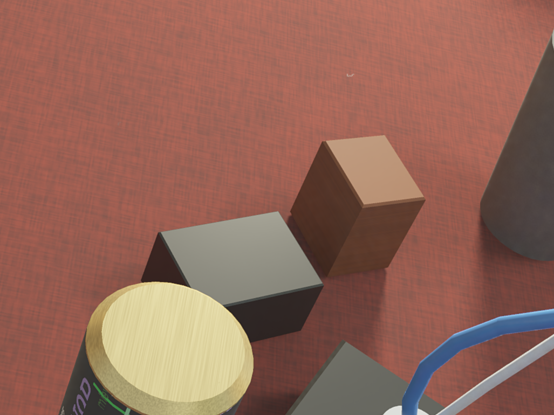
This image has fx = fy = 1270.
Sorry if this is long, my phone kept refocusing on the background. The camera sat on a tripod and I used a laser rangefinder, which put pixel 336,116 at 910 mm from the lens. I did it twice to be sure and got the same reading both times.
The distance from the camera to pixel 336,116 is 910 mm.
